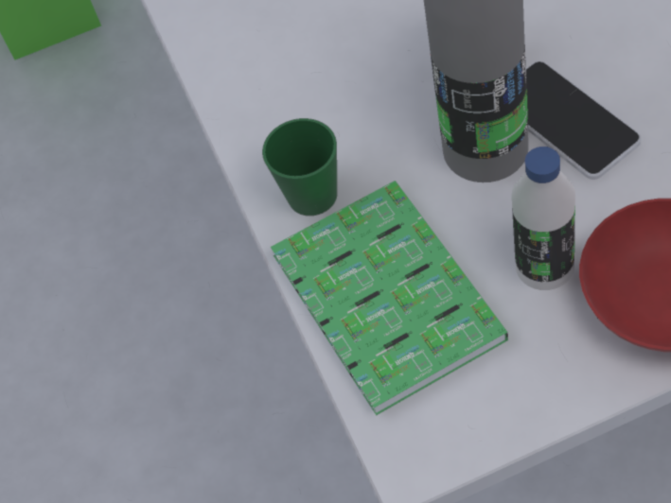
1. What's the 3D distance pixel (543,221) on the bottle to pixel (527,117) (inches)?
7.1 in
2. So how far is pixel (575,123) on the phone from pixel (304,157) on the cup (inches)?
11 in
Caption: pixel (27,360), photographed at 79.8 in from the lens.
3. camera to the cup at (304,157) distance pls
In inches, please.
52.9 in
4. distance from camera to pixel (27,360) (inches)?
79.8 in
